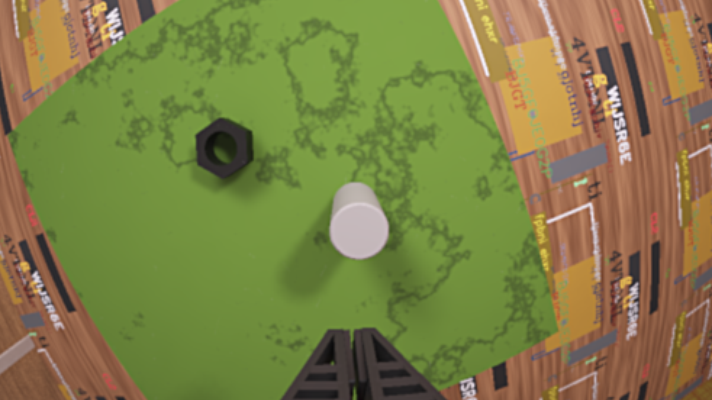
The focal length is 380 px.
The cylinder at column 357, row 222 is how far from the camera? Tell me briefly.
I'd say 209 millimeters.

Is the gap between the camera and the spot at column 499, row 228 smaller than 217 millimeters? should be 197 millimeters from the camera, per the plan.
No

